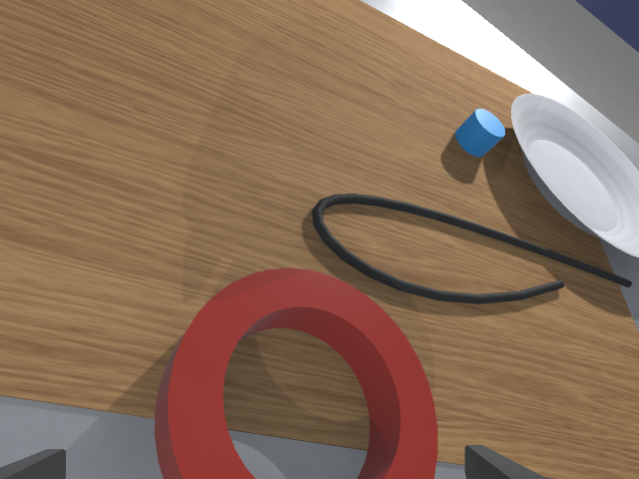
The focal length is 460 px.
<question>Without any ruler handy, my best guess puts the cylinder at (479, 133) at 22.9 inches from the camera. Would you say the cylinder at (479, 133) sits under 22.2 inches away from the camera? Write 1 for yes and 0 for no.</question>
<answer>1</answer>
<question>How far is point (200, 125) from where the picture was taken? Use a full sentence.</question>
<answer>Point (200, 125) sits 10.2 inches from the camera.</answer>
